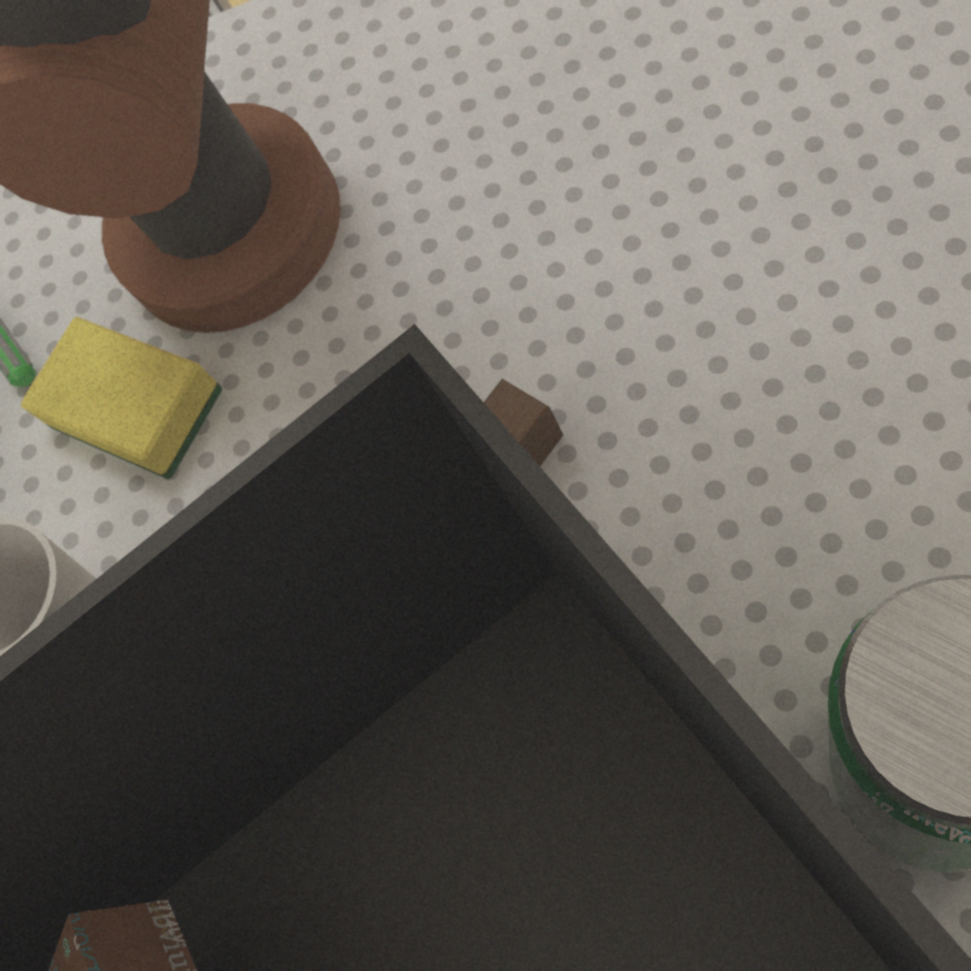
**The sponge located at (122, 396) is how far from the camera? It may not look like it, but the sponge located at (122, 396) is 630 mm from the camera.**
630 mm

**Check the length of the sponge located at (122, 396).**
91 mm

